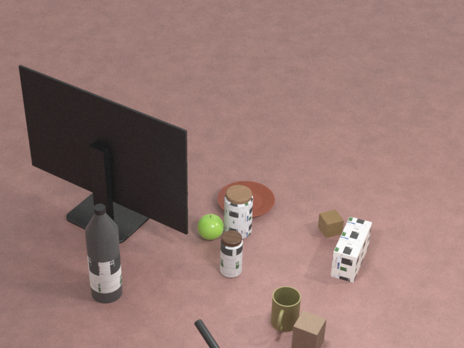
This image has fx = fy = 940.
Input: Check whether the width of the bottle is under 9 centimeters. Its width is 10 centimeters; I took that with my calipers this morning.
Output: no
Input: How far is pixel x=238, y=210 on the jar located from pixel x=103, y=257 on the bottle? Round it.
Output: 53 centimeters
